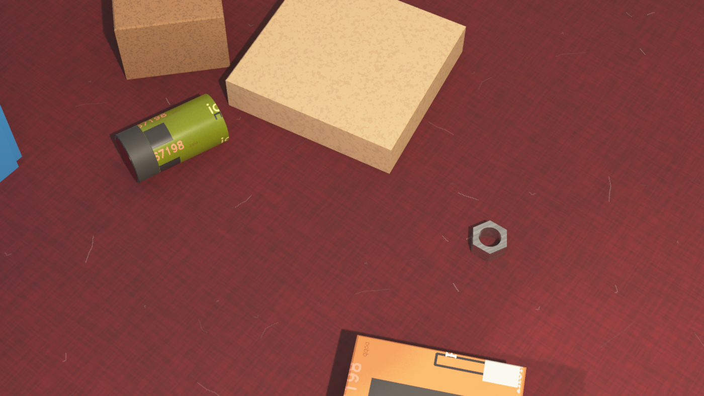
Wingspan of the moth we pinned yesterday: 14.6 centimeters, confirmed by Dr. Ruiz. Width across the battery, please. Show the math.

Depth ≈ 53.9 cm
Edge pixels: (161, 113), (183, 160)
Span in the image = sqrt((183 - 161)^2 + (160 - 113)^2) = 52 px
Focal length ≈ 1100 px
Real span = depth * span in the image / focal length = 53.9 * 52 / 1100 = 2.5 cm
